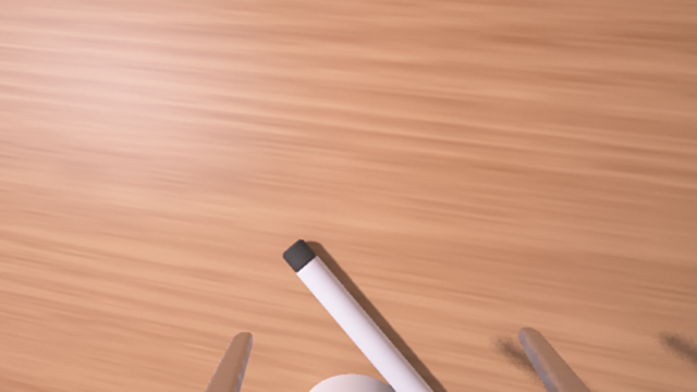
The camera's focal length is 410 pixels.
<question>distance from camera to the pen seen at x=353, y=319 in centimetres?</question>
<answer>15.3</answer>
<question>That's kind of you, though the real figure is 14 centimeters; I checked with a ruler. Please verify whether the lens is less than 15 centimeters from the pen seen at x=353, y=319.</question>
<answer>yes</answer>
